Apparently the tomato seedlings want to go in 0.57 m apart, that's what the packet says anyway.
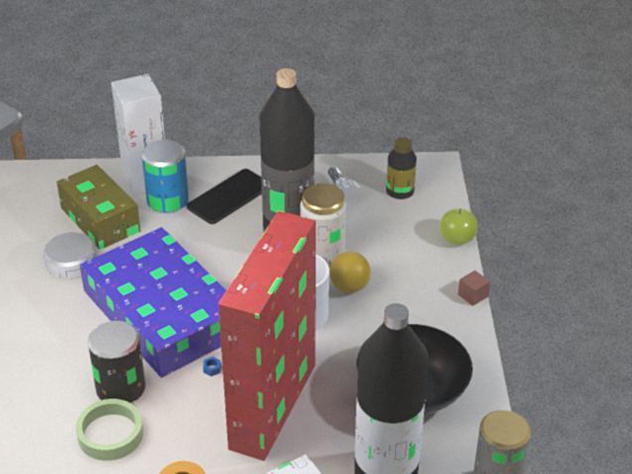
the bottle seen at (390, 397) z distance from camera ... 1.54 m
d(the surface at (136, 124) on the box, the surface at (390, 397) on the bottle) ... 0.77 m
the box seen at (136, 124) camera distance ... 2.07 m
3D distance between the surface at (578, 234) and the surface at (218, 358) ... 1.48 m
